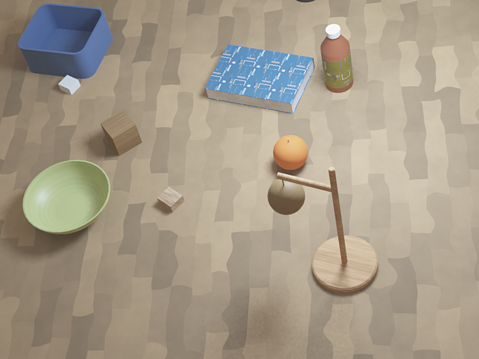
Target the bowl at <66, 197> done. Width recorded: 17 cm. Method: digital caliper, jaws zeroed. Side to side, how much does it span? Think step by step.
Real size = 17.0 cm, as given
Answer: 17.0 cm
